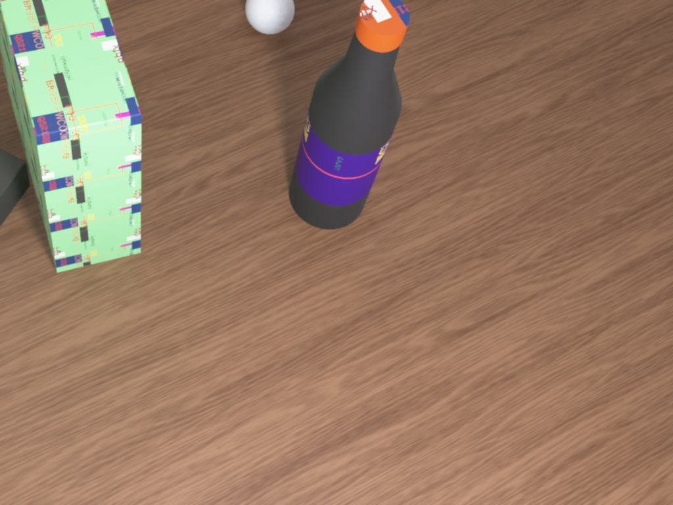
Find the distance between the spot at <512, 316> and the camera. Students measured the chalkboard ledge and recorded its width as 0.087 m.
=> 0.867 m
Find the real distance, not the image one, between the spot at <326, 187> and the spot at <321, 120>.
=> 0.074 m
